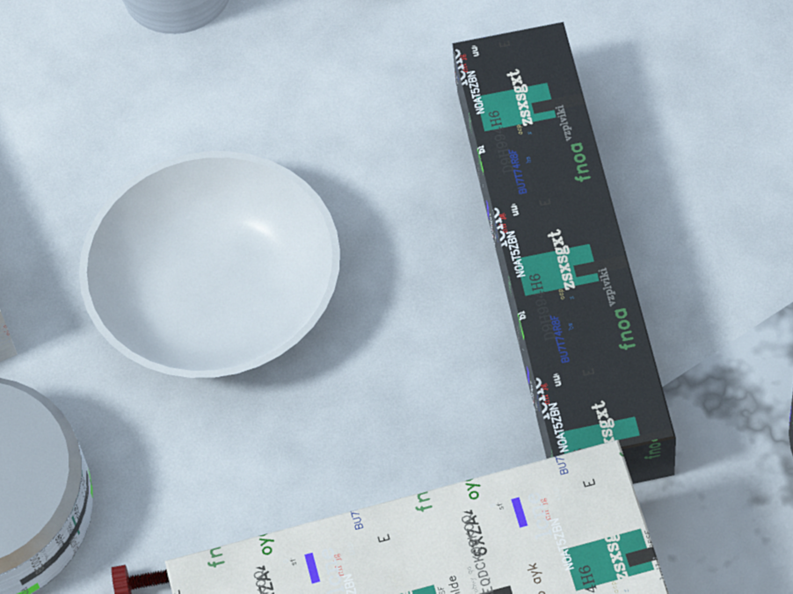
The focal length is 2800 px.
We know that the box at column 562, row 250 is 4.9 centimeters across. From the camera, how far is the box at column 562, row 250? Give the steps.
Physical size ~ 4.9 cm (from the question)
Endpoints: (502, 274), (623, 244)
Size in pixels = sqrt((623 - 502)**2 + (274 - 244)**2) = 125 px
Distance = focal length * physical size / size in pixels = 2800 * 4.9 / 125 = 109.8 cm
